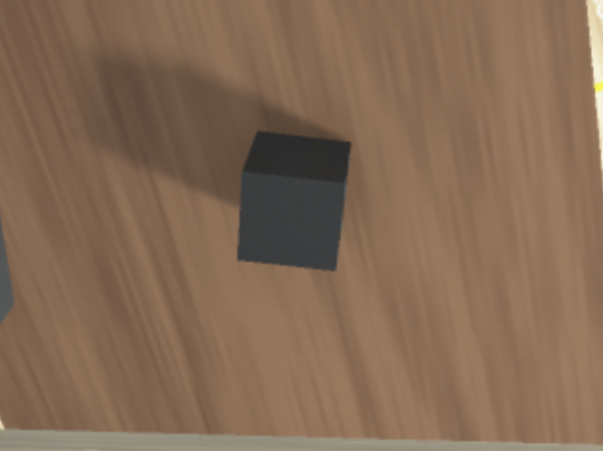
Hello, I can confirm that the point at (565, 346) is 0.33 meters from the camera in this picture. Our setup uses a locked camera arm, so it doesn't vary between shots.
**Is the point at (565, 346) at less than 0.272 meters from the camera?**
No

